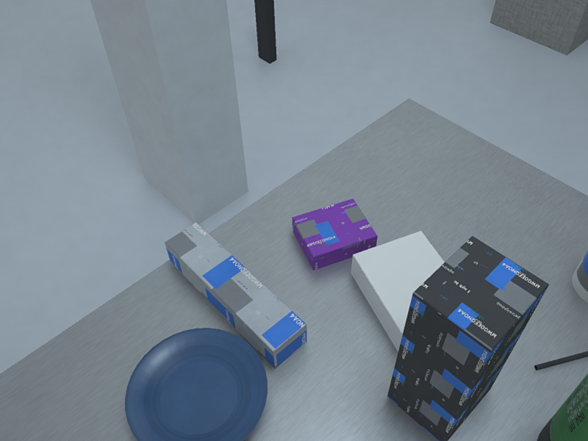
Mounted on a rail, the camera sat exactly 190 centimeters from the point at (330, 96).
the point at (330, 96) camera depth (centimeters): 190
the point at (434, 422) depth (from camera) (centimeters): 40.7
